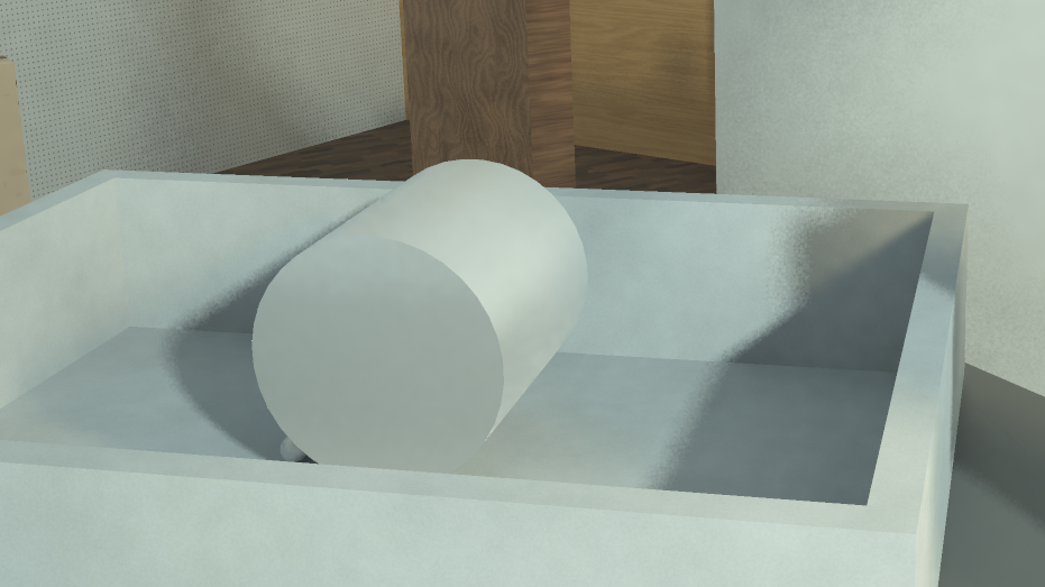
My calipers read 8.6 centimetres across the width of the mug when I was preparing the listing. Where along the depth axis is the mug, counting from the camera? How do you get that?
Real size = 8.6 cm, as given
Edge pixels: (347, 221), (491, 432)
Apparent size = √((491 − 347)² + (432 − 221)²) = 255 px
Focal length ≈ 1620 px
Distance from the camera = focal length × real size ÷ apparent size = 1620 × 8.6 ÷ 255 = 54.6 cm
